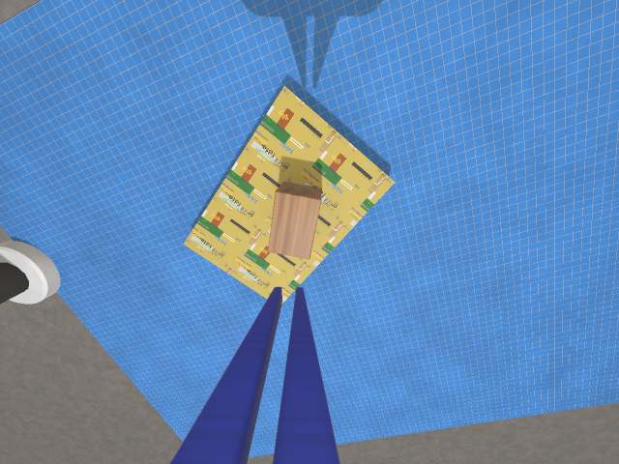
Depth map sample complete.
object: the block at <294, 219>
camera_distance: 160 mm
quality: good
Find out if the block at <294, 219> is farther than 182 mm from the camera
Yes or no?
no
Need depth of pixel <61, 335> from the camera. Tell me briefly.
1237 mm.
